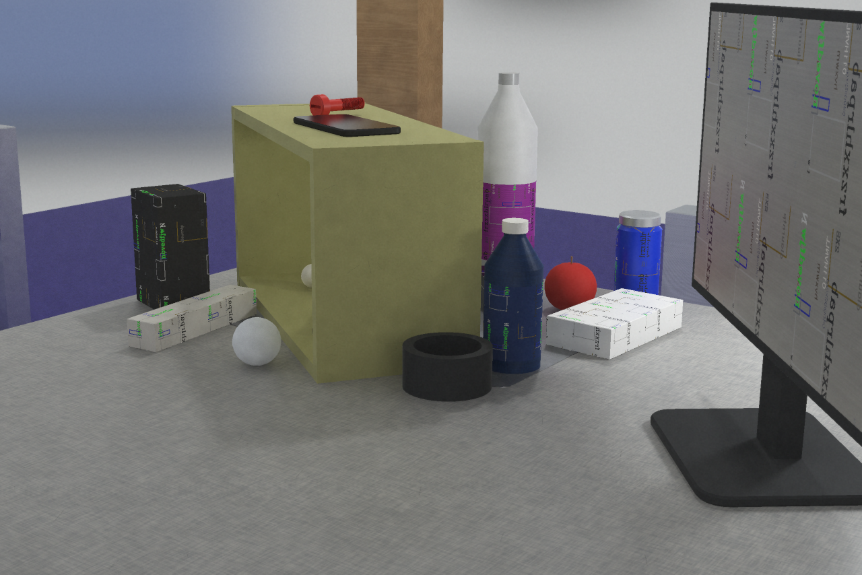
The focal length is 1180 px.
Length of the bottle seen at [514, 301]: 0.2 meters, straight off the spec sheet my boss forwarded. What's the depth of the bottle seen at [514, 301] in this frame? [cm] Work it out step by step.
True span ≈ 20.0 cm, as given
Endpoints: (511, 373), (515, 218)
Span in the image = √((515 − 511)² + (373 − 218)²) = 155 px
Distance from the camera = focal length × true span ÷ span in the image = 1180 × 20.0 ÷ 155 = 152.3 cm
